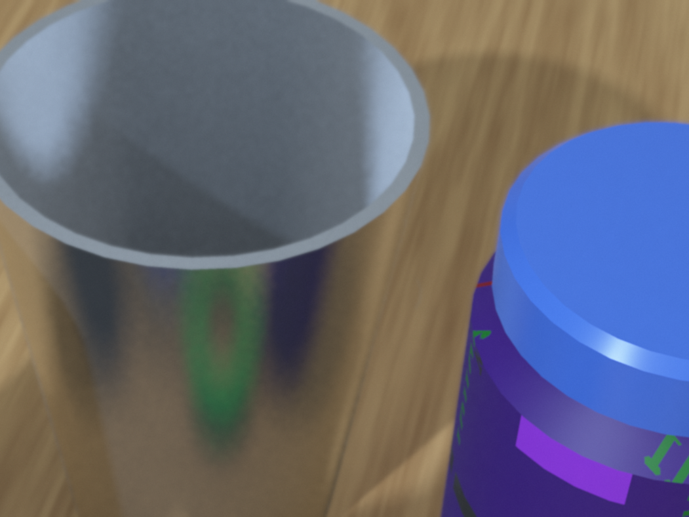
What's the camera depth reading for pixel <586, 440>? 23.7 cm
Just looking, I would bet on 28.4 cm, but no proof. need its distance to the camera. 23.7 cm
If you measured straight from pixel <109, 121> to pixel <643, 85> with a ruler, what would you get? 21 cm
